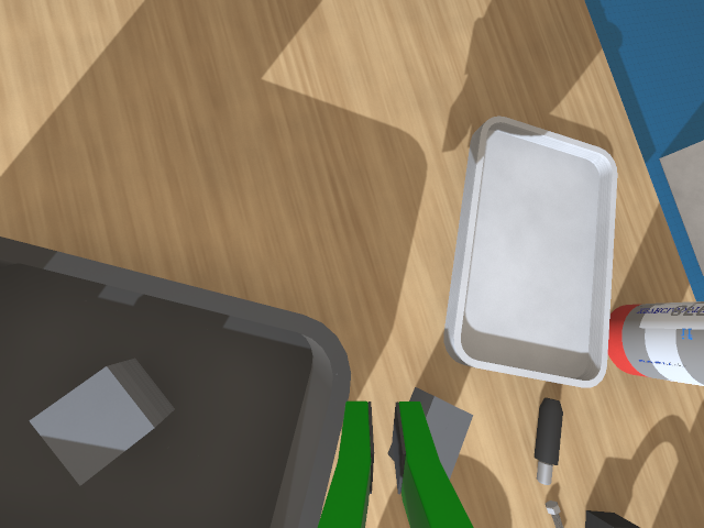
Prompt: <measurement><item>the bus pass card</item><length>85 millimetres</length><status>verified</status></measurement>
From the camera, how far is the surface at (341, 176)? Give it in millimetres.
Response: 253 millimetres

